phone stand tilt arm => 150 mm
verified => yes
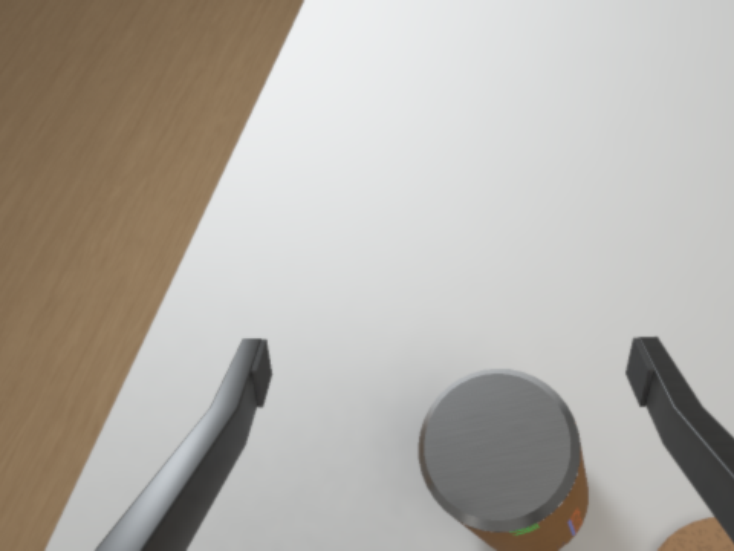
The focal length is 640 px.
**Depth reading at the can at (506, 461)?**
279 mm.

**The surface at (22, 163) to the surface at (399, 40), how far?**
1620 mm.

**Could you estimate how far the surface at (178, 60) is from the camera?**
1873 mm.

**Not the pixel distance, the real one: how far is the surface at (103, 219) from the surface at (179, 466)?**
1623 mm.

